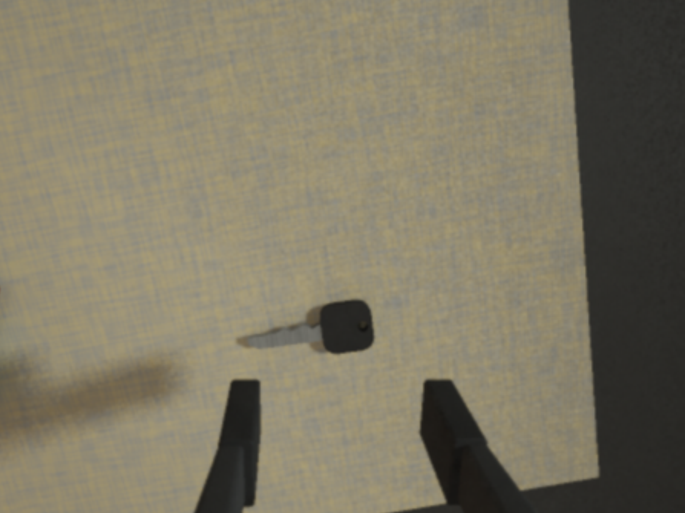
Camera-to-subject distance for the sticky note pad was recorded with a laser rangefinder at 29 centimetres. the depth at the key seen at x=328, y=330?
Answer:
Approximately 17.7 centimetres.
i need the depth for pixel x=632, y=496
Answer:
Roughly 21.4 centimetres.
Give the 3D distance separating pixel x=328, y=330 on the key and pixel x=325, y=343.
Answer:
It comes to 0.5 centimetres.
